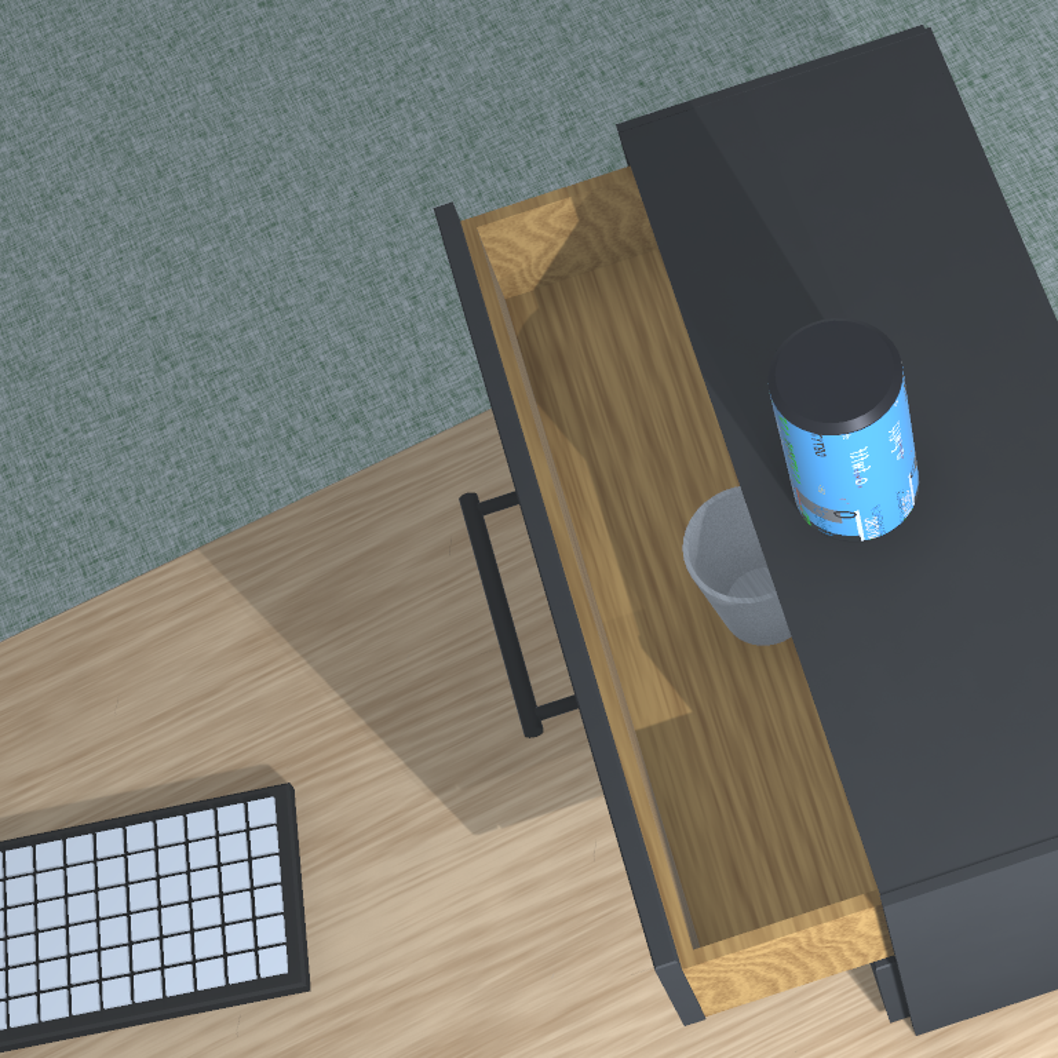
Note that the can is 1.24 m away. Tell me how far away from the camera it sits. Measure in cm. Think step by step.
Distance from the camera ≈ 124.0 cm (given)
There's nothing to calculate: the depth is 124.0 cm.
